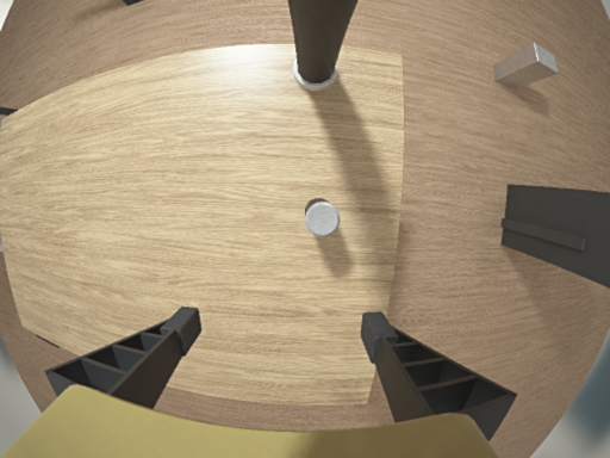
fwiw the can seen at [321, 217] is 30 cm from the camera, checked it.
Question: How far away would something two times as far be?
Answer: That comes to 60 cm.

